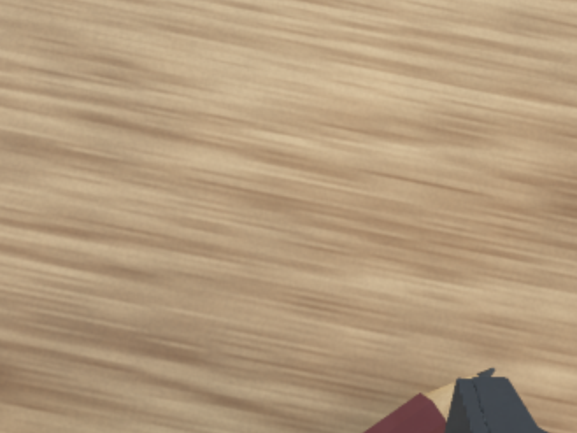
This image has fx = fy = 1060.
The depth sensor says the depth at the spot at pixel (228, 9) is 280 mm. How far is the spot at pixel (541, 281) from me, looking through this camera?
274 mm from the camera.
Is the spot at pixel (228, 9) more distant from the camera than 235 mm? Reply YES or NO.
YES
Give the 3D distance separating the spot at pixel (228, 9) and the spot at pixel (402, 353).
It comes to 99 mm.
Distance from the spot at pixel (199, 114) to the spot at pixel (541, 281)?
96 mm
